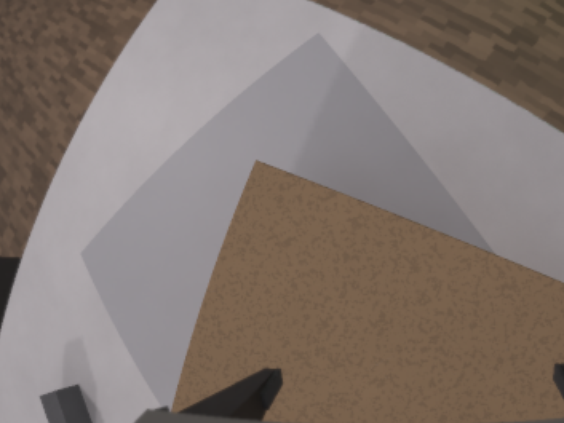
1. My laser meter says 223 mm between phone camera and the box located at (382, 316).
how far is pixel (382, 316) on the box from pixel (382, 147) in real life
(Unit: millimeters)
138 millimetres
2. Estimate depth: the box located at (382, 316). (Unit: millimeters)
223 millimetres
